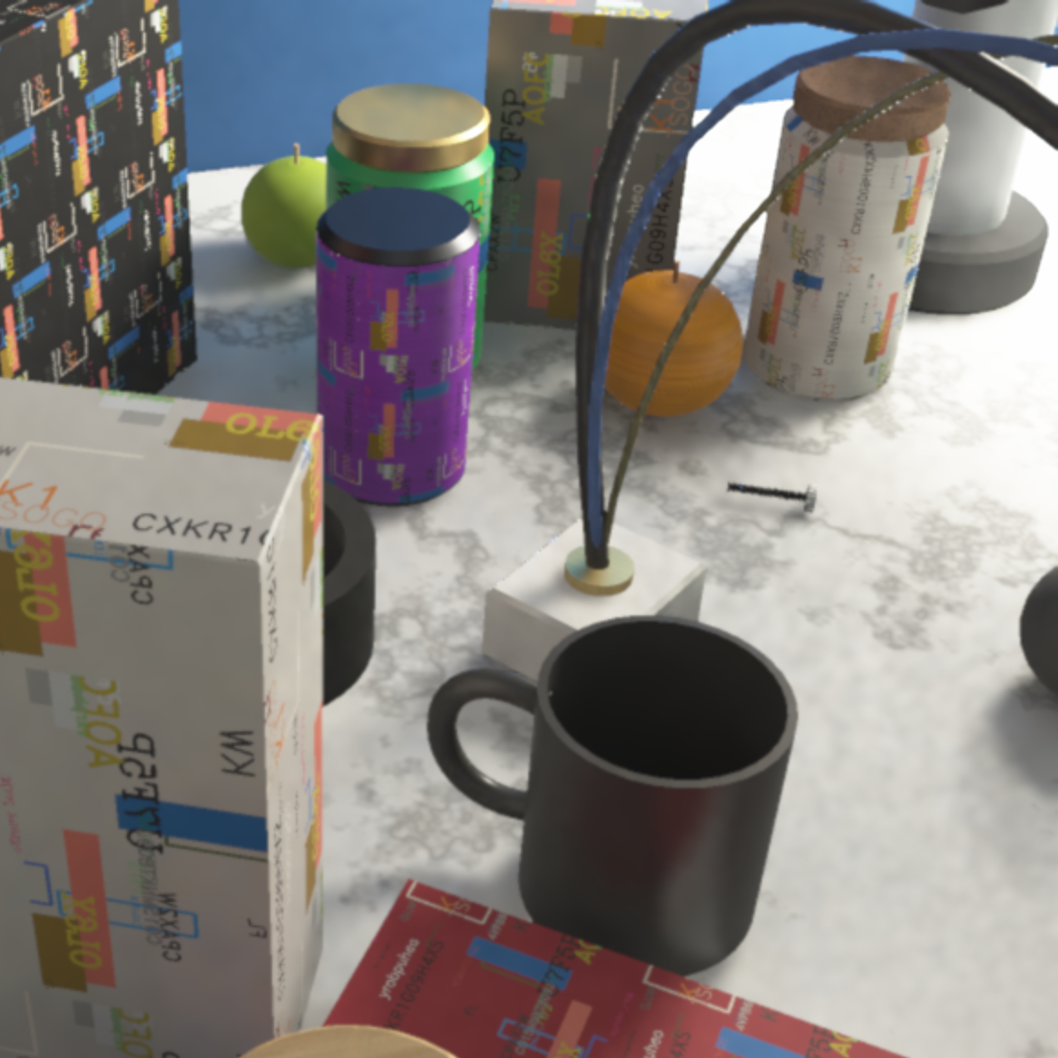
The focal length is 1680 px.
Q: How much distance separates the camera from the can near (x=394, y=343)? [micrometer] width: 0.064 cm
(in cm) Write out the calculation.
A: 0.064 cm can't be right, so I'll go by the picture.
Physical span ≈ 6.4 cm
Opposite edges: (316, 346), (472, 346)
Apparent span = 472 - 316 = 156 px
Distance = focal length * physical span / apparent span = 1680 * 6.4 / 156 = 68.9 cm
